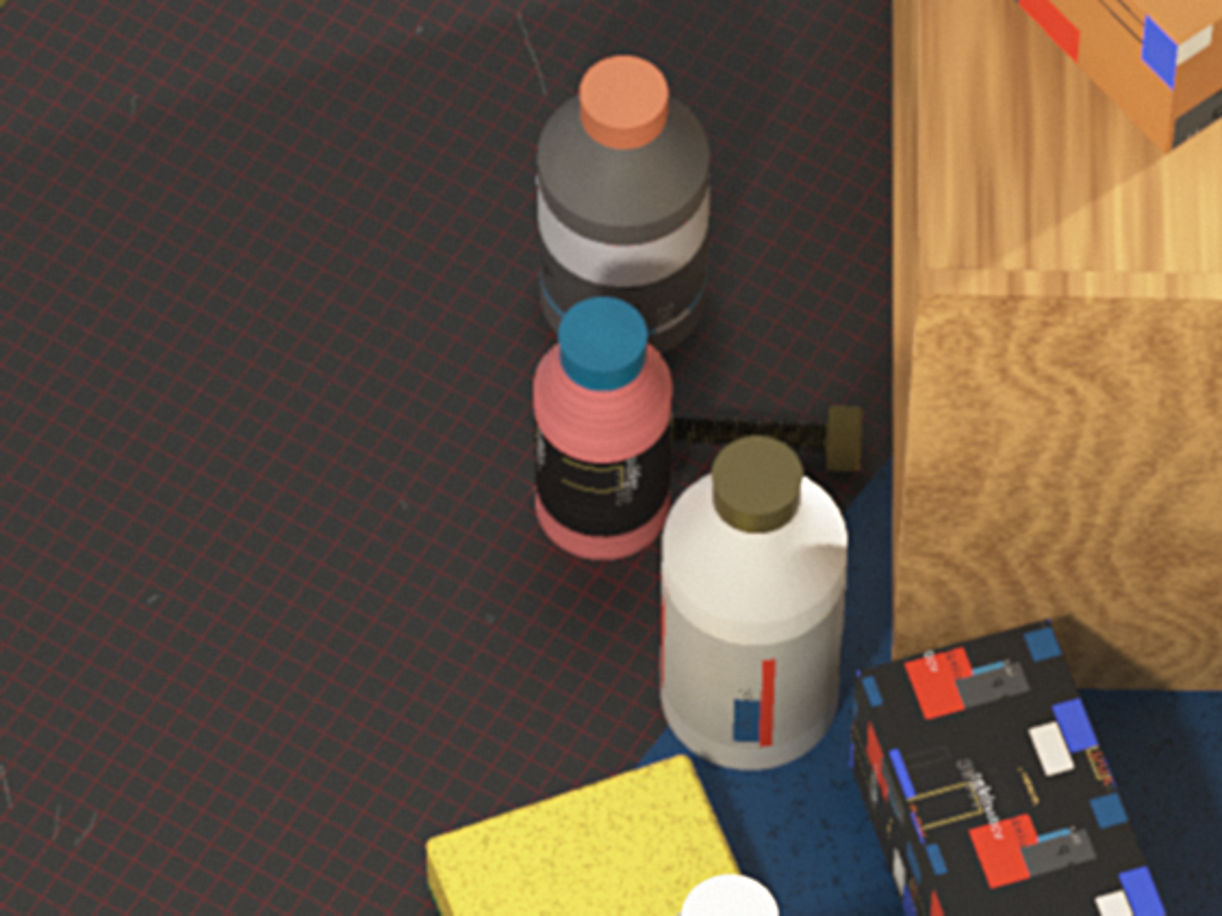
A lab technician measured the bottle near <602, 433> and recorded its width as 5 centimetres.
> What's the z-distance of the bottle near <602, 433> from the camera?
The depth is 260 centimetres.
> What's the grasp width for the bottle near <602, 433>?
No need to estimate: it's 5 centimetres.
